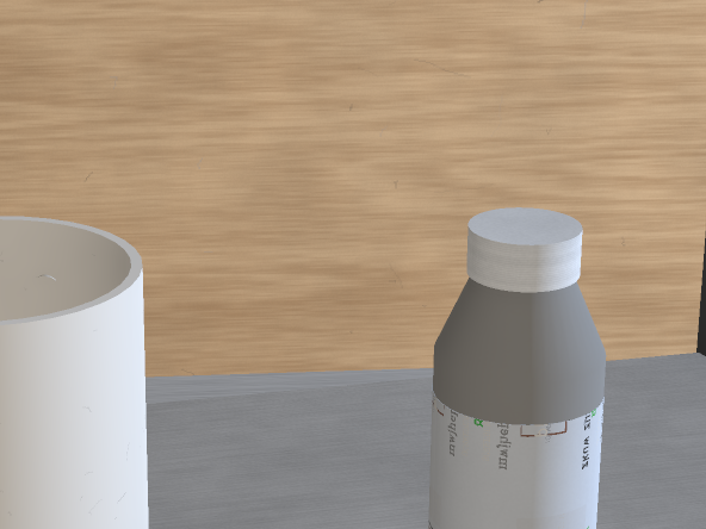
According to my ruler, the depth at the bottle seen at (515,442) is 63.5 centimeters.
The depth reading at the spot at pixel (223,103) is 121.3 centimeters.
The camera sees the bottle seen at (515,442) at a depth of 63.5 centimeters.
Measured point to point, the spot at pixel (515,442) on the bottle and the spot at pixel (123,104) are 61.4 centimeters apart.
